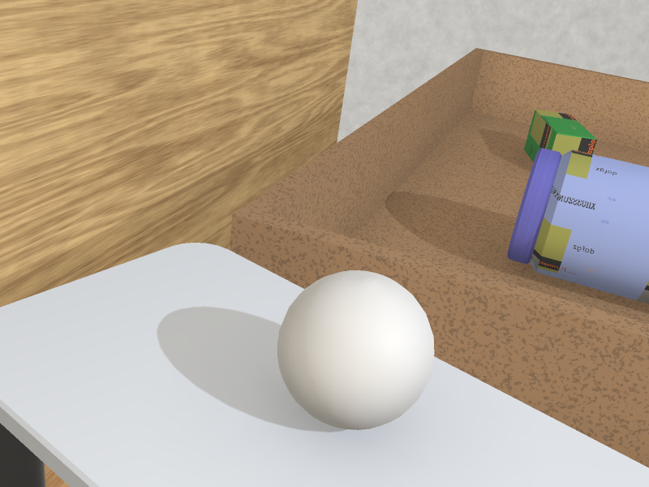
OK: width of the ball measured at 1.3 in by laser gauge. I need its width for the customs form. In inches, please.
1.3 in
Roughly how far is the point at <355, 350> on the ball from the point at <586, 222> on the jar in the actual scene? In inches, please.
8.9 in
